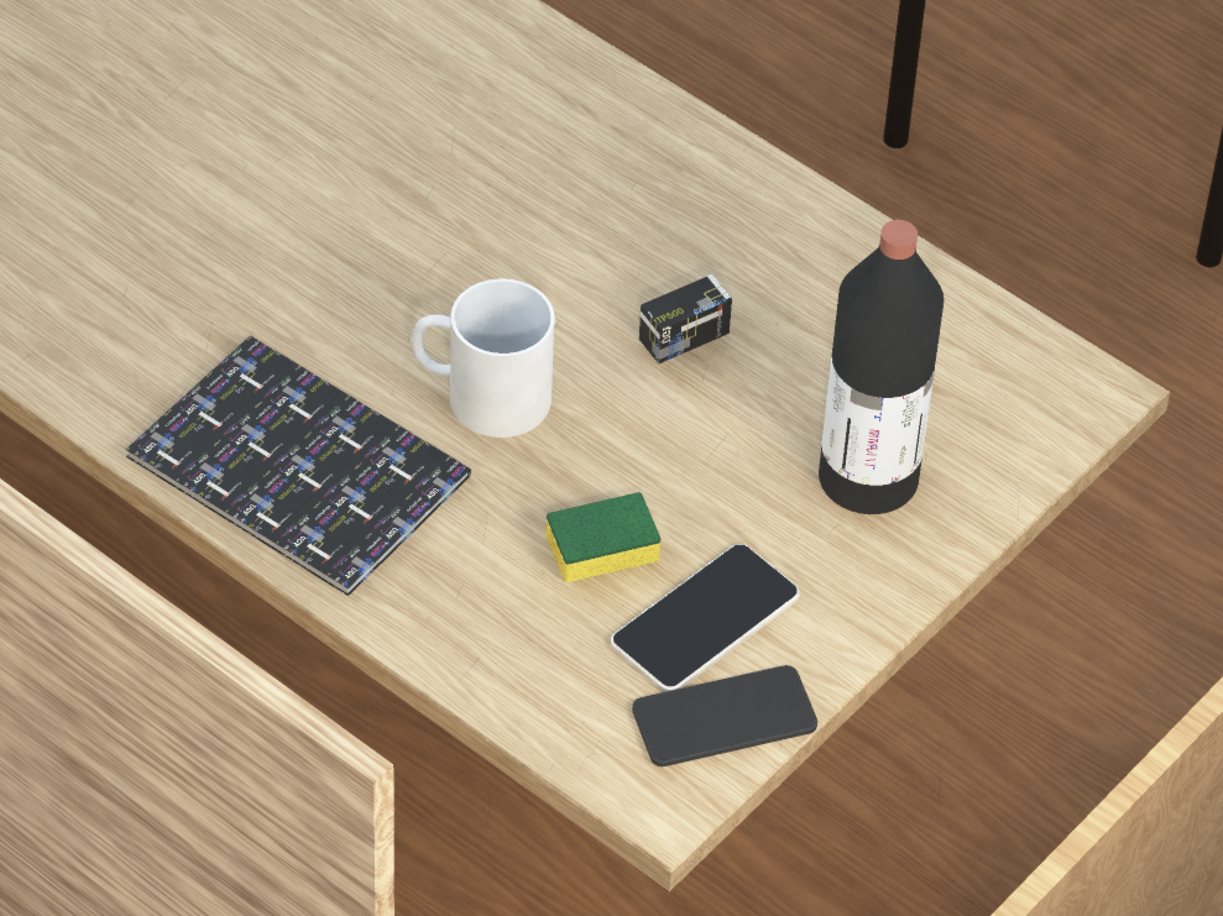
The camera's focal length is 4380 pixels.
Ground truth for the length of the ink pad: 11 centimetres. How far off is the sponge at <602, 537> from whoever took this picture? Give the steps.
Real span ≈ 9.1 cm
Edges: (552, 549), (654, 525)
Apparent span = √((654 − 552)² + (549 − 525)²) = 105 px
Distance = focal length × real span / apparent span = 4380 × 9.1 / 105 = 379.6 cm
